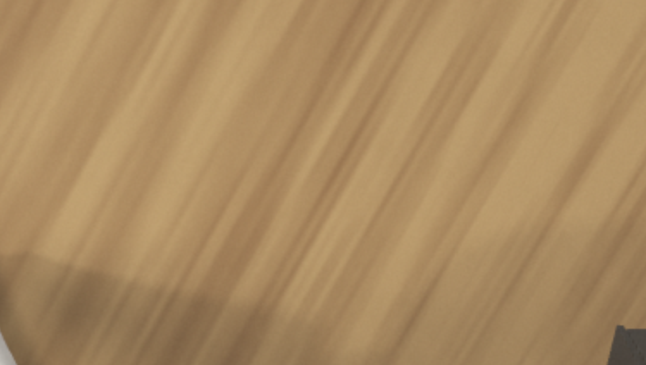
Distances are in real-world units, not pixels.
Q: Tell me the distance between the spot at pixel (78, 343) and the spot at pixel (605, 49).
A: 11 cm
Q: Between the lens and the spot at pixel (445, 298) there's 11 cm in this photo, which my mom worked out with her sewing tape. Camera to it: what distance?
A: 11 cm
